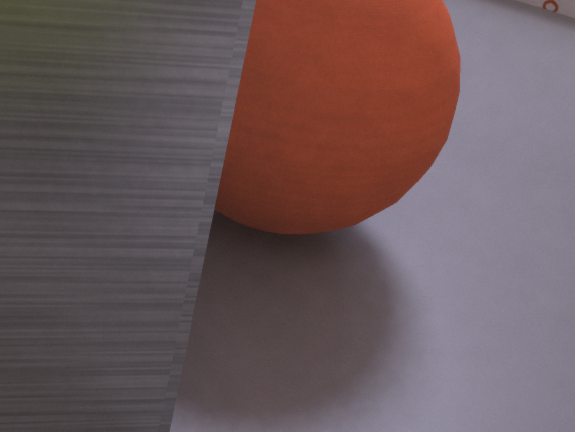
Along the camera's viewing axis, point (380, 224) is 28.4 cm out.
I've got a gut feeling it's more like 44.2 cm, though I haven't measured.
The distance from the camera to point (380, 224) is 28.4 cm.
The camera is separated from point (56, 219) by 18.8 cm.
